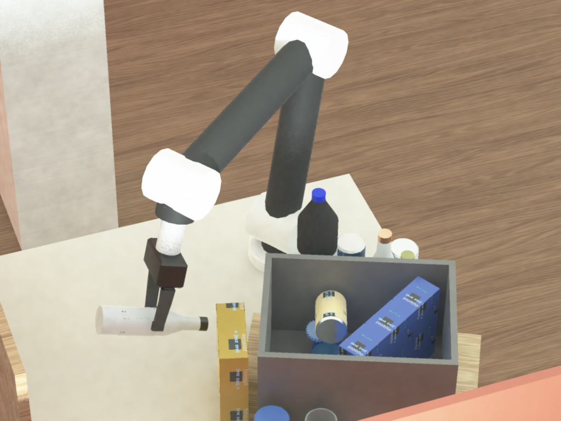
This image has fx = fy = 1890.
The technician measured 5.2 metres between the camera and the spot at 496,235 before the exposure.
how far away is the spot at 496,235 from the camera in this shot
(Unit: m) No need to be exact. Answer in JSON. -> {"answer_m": 5.2}
